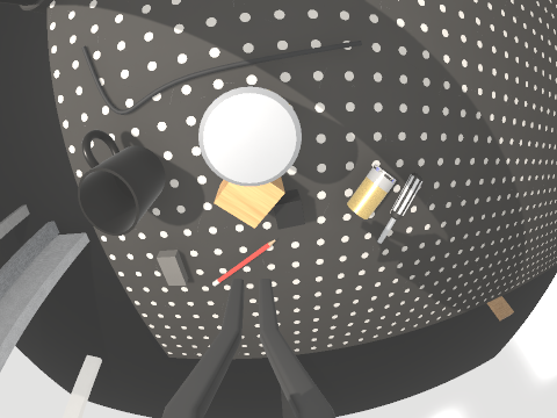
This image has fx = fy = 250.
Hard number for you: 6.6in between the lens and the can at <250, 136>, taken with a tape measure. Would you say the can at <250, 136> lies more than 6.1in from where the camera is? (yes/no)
yes

